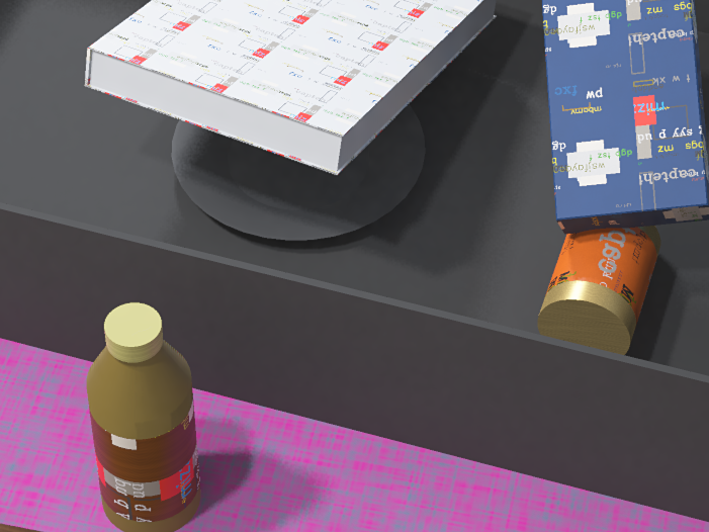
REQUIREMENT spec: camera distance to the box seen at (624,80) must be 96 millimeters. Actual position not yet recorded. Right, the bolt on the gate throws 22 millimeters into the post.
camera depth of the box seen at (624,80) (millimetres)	1350
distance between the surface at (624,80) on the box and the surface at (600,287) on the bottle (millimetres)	125
